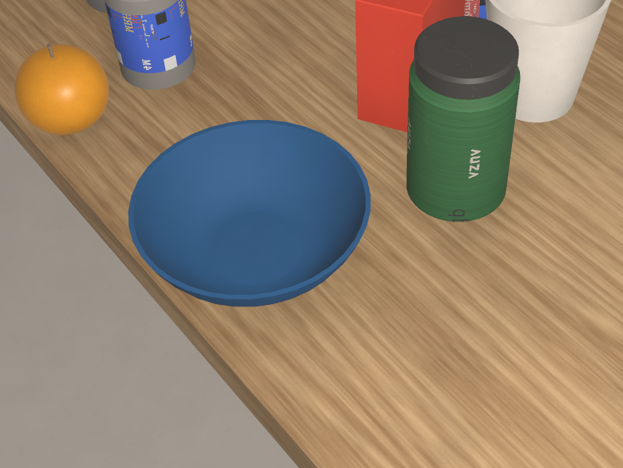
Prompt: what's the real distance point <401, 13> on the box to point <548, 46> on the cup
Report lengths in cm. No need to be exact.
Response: 9 centimetres.

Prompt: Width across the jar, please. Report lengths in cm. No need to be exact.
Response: 6 centimetres.

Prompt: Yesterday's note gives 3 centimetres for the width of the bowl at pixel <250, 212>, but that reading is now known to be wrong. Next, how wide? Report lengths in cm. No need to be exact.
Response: 14 centimetres.

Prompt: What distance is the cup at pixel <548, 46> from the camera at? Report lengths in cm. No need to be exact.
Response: 67 centimetres.

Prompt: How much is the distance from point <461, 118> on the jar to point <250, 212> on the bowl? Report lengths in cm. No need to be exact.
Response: 15 centimetres.

